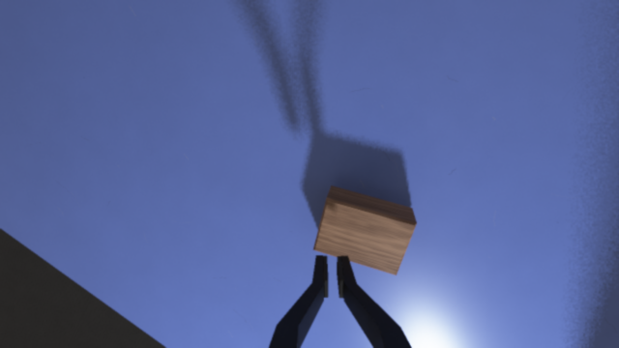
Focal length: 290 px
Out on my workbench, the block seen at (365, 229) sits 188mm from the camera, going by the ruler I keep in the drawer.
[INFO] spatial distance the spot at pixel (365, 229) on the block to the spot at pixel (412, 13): 132mm.
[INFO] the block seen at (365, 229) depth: 188mm.
